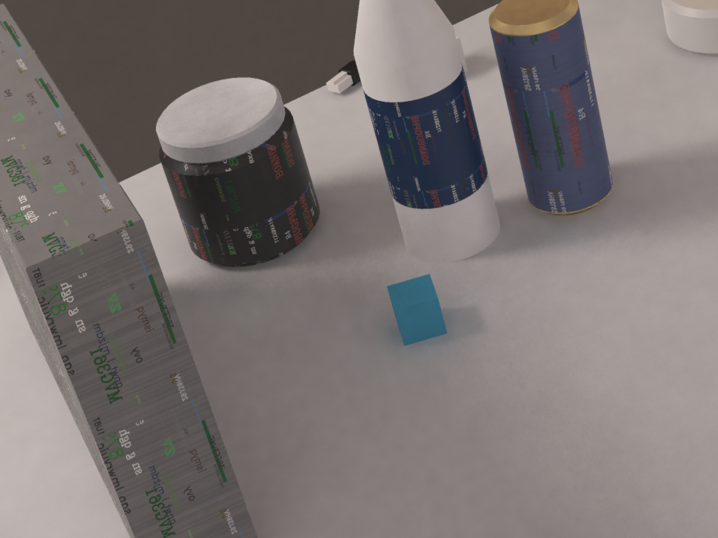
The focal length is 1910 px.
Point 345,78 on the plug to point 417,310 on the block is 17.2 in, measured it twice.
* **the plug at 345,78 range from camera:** 73.2 in.
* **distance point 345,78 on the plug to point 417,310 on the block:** 17.2 in.
